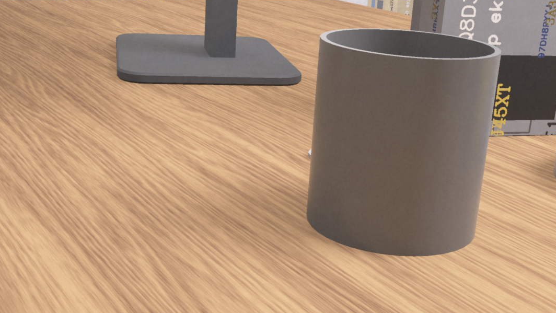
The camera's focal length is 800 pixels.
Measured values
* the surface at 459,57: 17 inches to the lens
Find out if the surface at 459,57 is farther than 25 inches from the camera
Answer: no
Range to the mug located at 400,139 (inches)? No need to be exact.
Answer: about 15 inches
